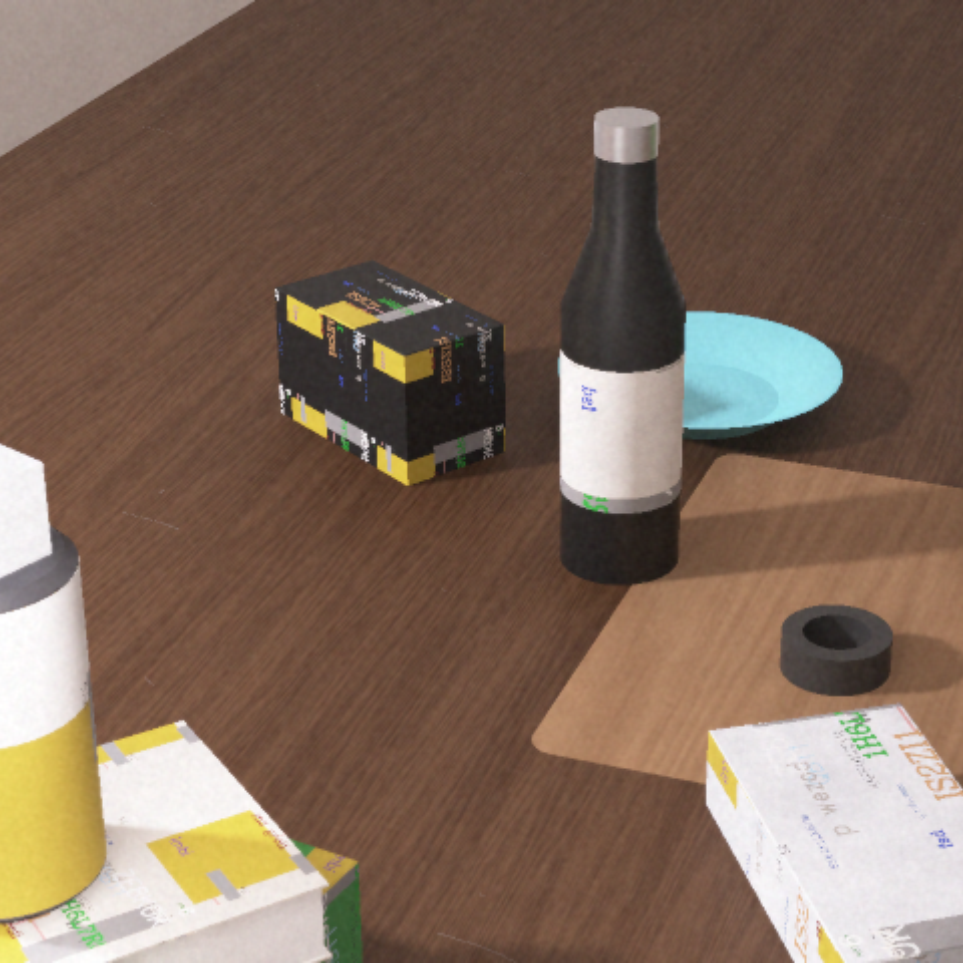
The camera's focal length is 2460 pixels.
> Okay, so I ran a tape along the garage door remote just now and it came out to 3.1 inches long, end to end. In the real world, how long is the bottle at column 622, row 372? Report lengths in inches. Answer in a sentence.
The true length of the bottle at column 622, row 372, not its pixel size, is 9.3 inches.
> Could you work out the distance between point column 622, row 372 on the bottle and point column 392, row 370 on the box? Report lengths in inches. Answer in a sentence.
From point column 622, row 372 on the bottle to point column 392, row 370 on the box it is 6.8 inches.
